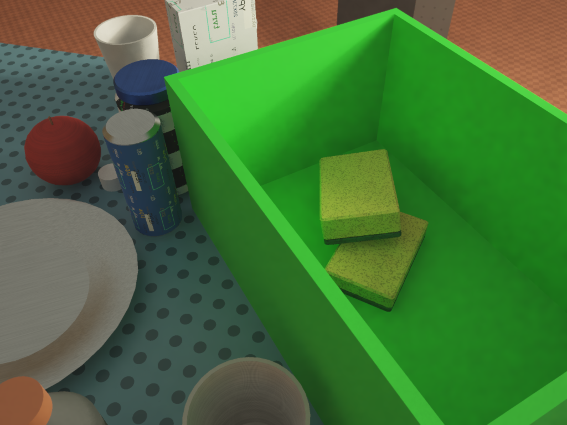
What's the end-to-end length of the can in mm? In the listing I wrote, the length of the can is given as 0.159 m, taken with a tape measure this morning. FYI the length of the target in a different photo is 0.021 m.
159 millimetres

